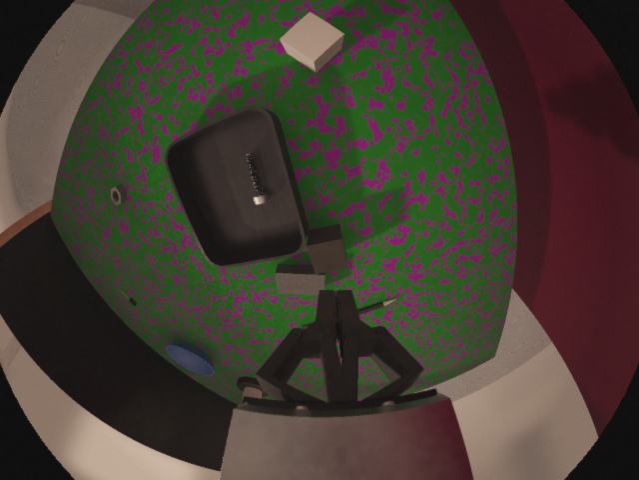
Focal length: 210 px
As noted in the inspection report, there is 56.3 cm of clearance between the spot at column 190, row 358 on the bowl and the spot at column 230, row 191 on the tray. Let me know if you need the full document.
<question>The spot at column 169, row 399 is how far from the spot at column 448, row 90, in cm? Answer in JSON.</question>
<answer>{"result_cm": 108.6}</answer>
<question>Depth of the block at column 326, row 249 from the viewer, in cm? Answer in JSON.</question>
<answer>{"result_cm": 25.7}</answer>
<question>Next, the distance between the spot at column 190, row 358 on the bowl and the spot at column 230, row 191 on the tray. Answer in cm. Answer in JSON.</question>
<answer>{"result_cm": 56.3}</answer>
